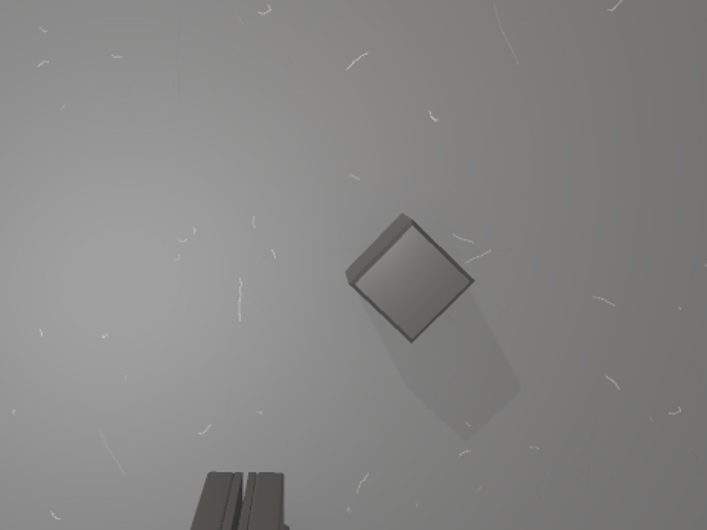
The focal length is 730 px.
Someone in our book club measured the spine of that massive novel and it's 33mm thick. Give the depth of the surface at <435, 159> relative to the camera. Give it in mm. I'd say 207 millimetres.
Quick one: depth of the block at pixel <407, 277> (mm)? I'd say 188 millimetres.
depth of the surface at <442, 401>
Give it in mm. Depth: 217 millimetres.
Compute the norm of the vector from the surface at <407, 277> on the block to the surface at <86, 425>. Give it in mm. 108 millimetres
